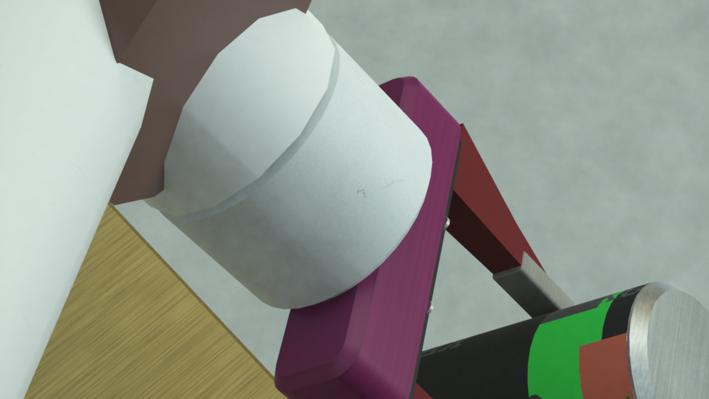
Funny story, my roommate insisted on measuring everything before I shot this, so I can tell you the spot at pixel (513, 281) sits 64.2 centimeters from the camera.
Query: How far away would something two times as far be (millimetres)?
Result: 1284 millimeters
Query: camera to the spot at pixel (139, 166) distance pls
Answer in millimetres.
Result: roughly 482 millimeters
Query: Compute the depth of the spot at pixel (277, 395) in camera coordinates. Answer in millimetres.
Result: roughly 882 millimeters
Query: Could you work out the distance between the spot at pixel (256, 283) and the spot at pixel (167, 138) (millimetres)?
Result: roughly 72 millimeters
